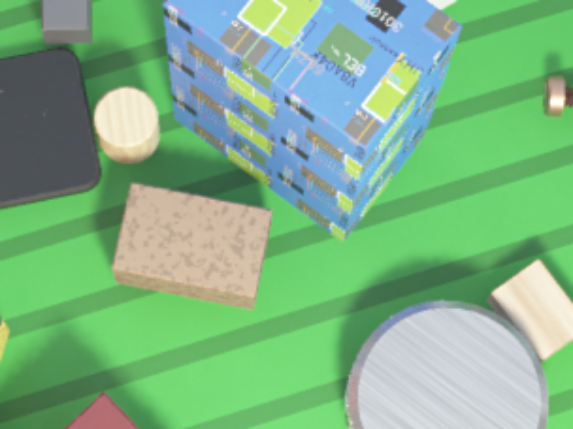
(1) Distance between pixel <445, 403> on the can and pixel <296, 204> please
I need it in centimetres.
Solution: Looks like 11.4 centimeters.
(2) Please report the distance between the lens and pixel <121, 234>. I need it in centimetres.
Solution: It's 87 centimeters away.
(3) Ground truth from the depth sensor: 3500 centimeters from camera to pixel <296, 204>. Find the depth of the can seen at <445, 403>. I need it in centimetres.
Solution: 85.4 centimeters.
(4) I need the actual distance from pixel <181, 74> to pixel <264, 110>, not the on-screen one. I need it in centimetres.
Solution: ~5.5 centimeters
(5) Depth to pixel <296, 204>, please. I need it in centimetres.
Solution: I think there's been a mix-up: it looks like 89.9 centimeters, not 3500 centimeters.
